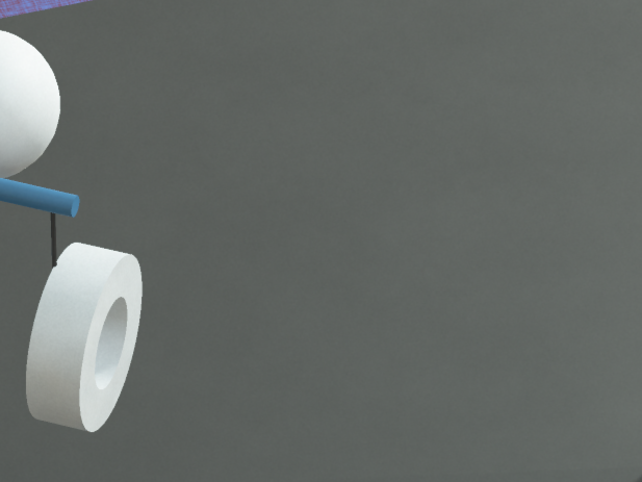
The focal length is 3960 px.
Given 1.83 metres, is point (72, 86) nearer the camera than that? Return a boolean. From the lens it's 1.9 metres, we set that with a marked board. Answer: False
